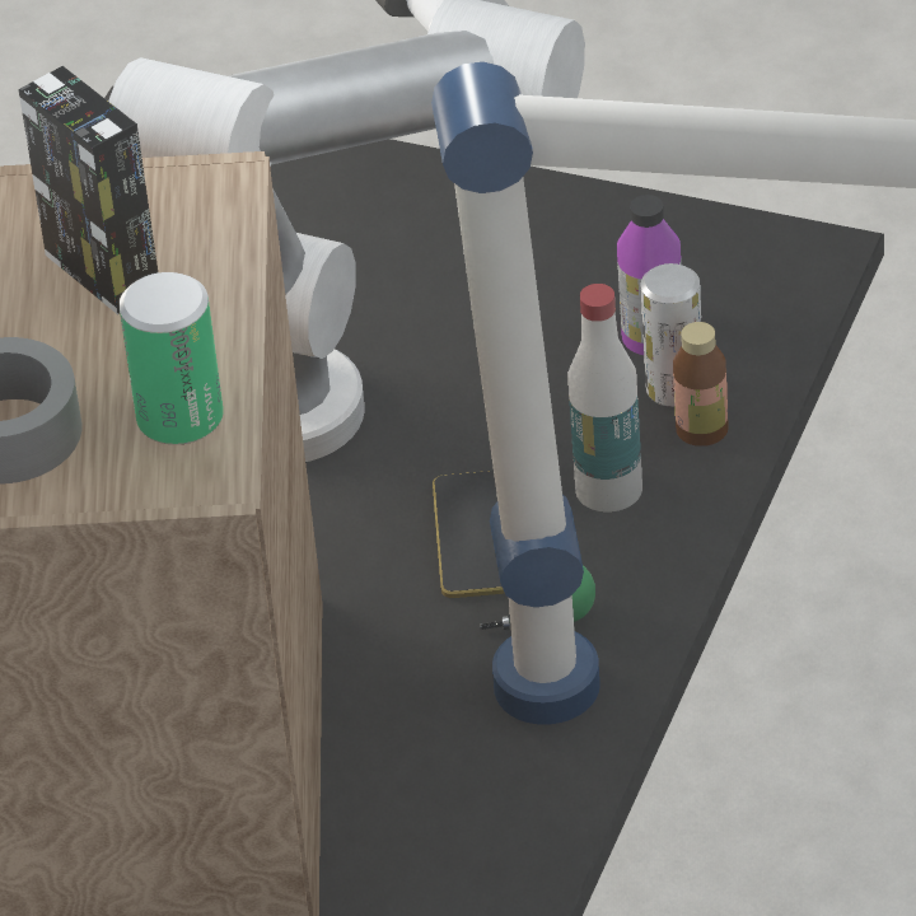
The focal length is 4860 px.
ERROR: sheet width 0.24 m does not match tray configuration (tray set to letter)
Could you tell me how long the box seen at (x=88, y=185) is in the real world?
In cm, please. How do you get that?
Distance from the camera ≈ 373.5 cm
Edge pixels: (72, 72), (110, 308)
Size in the image = √((110 − 72)² + (308 − 72)²) = 239 px
Actual size = distance from the camera × size in the image / focal length = 373.5 × 239 / 4860 = 18.4 cm
